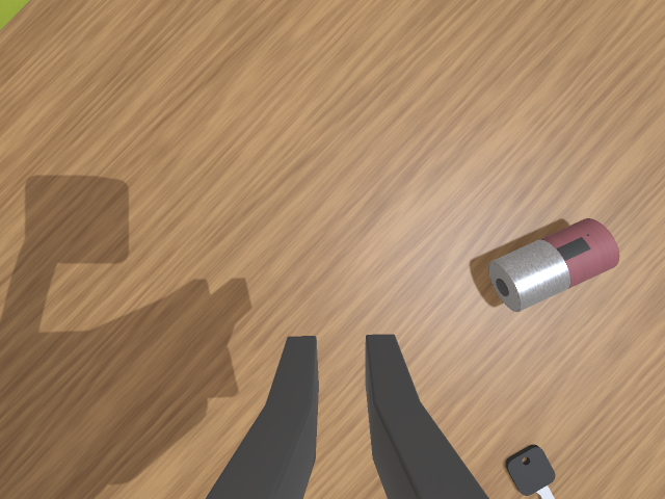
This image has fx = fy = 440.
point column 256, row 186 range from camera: 21 cm
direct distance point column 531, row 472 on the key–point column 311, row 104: 21 cm
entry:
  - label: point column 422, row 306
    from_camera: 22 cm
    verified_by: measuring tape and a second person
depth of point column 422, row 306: 22 cm
